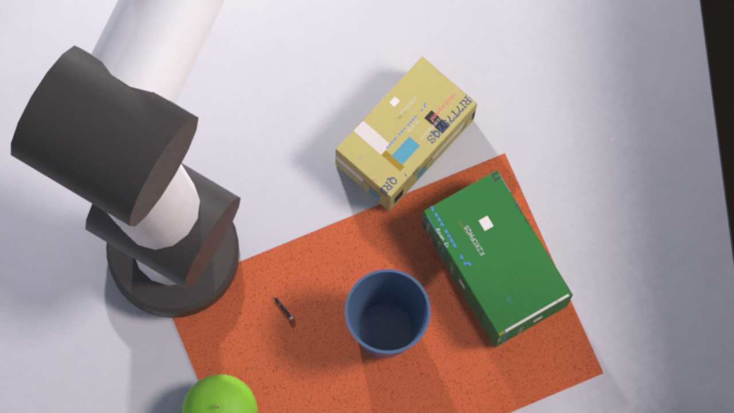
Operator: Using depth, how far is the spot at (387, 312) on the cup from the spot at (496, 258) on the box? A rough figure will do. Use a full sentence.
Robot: Between the spot at (387, 312) on the cup and the spot at (496, 258) on the box, the distance is 13 centimeters.
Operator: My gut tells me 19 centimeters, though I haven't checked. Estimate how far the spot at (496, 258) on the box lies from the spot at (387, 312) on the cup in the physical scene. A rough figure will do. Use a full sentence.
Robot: A straight line from the spot at (387, 312) on the cup to the spot at (496, 258) on the box would be 13 centimeters long.
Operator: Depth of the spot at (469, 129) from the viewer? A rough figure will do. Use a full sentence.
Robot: The distance from the camera to the spot at (469, 129) is 276 centimeters.
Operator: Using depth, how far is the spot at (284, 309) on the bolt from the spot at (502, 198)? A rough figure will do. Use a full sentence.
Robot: The vector from the spot at (284, 309) on the bolt to the spot at (502, 198) has a length of 26 centimeters.
